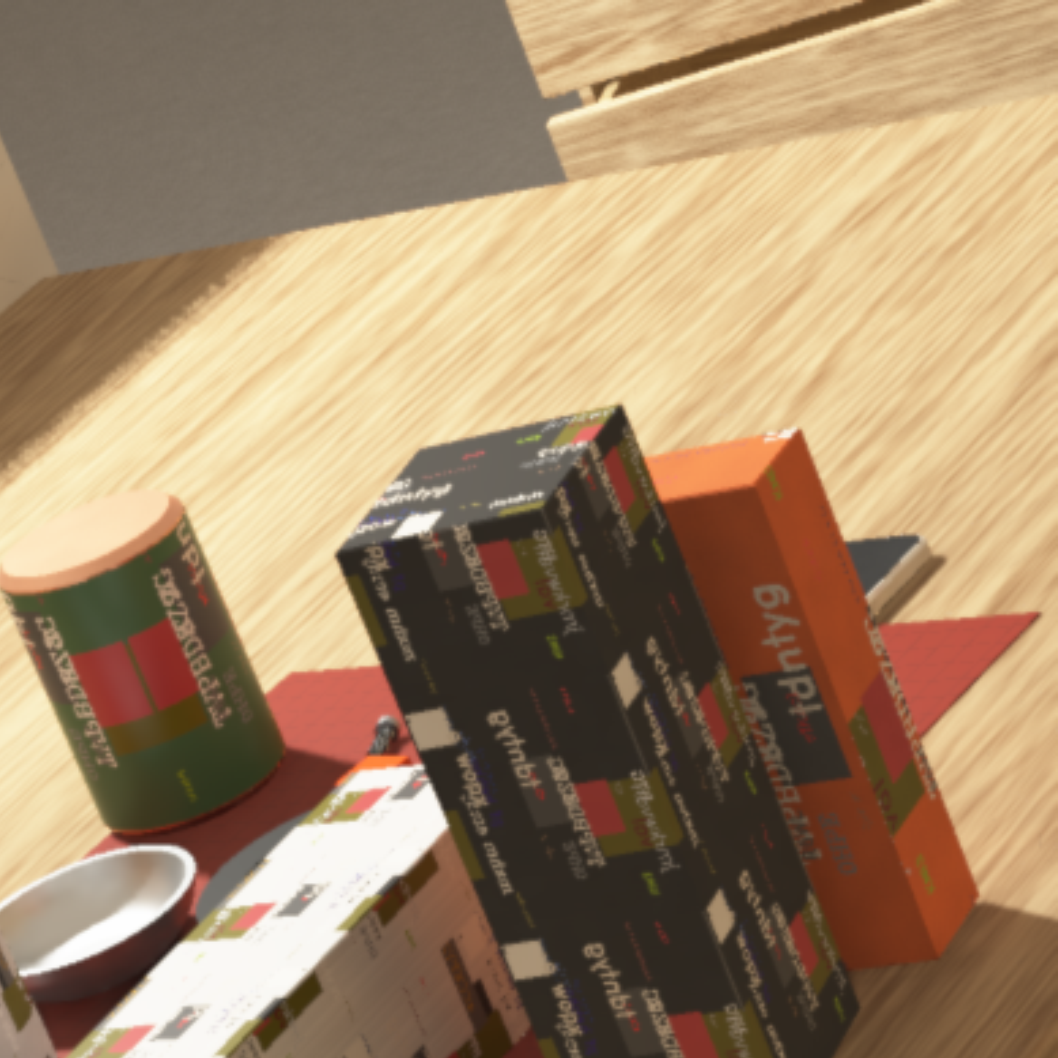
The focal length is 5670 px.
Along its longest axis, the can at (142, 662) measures 0.12 m.
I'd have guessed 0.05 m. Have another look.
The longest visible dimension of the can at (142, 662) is 0.12 m.
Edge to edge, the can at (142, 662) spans 0.07 m.
